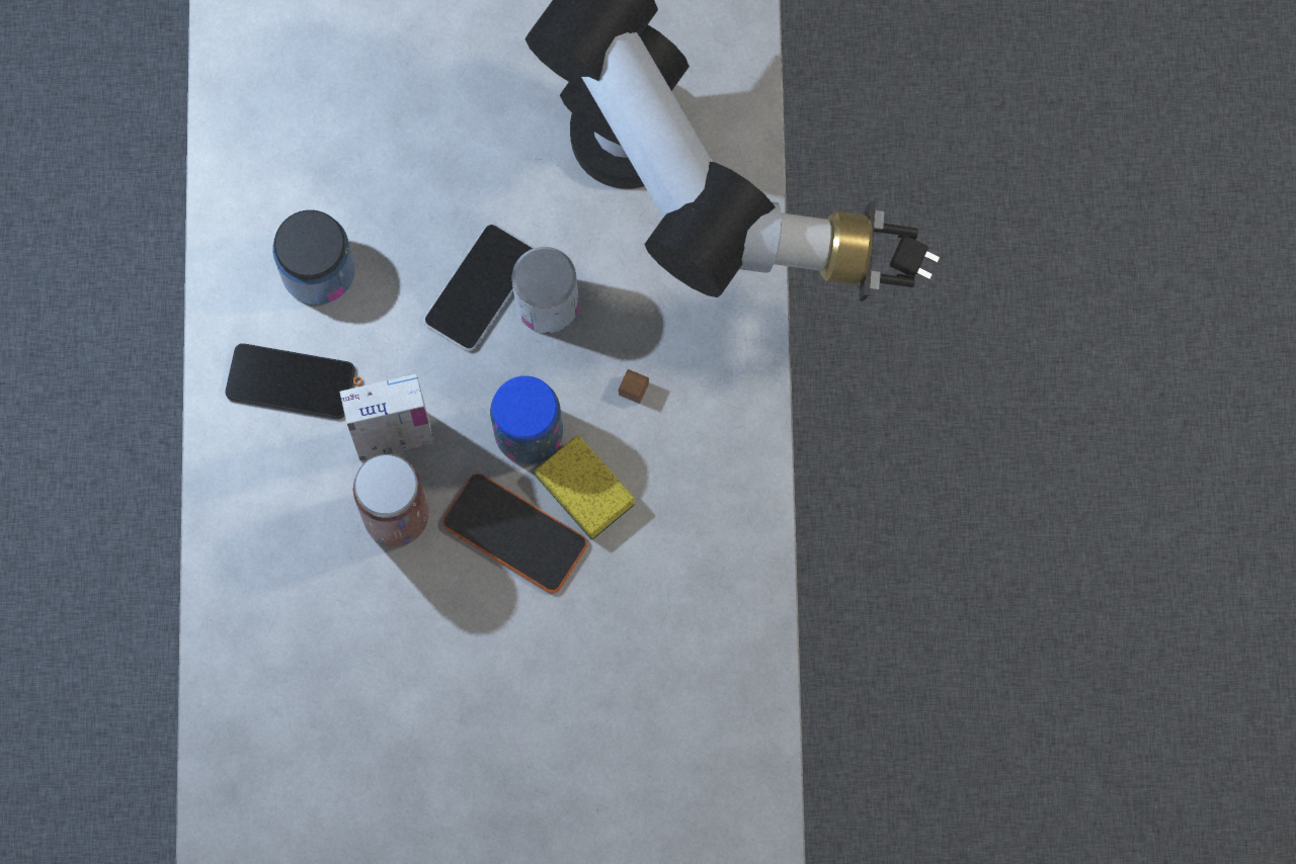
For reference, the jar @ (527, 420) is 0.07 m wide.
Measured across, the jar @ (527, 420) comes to 0.07 m.
